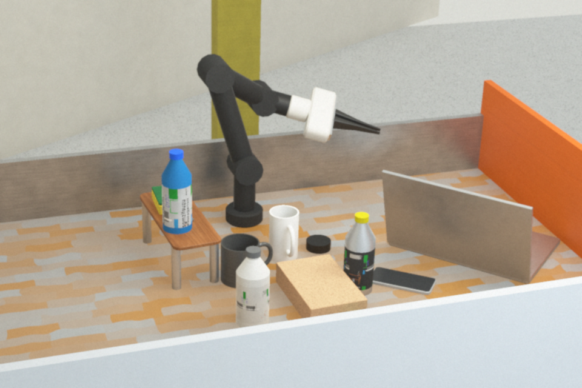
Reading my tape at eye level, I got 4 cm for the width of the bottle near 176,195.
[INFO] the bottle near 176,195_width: 4 cm
